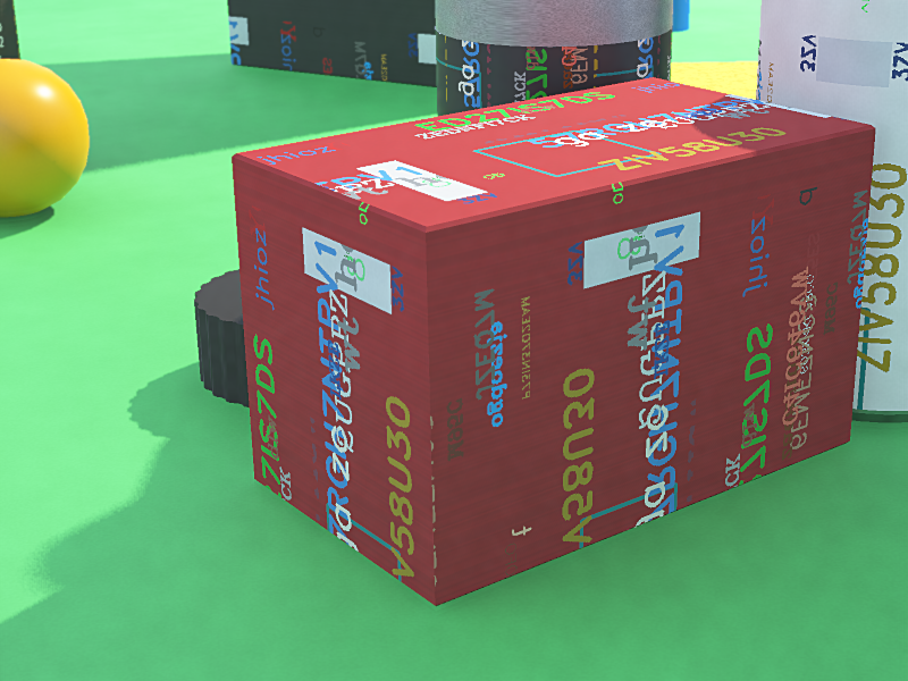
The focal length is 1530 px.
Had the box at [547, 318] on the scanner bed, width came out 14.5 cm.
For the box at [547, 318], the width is 14.5 cm.
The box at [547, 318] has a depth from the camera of 30.3 cm.
